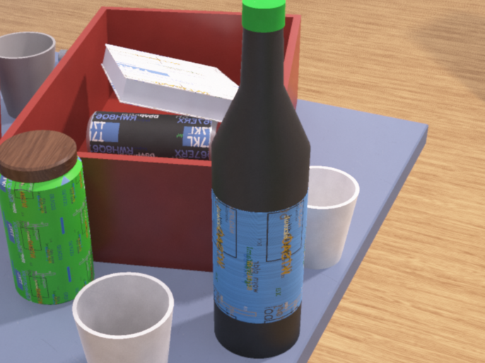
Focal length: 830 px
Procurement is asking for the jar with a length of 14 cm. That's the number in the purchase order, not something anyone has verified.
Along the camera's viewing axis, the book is 82 cm out.
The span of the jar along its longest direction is 16 cm.
